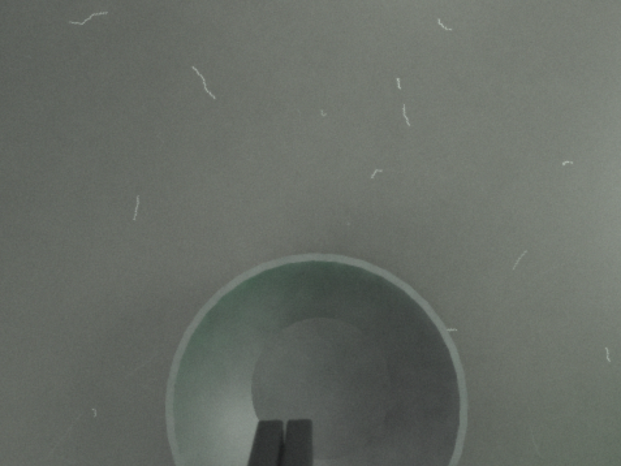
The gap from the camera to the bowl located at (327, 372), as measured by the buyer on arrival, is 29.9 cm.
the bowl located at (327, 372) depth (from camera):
29.9 cm.
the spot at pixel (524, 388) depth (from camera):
29.5 cm.
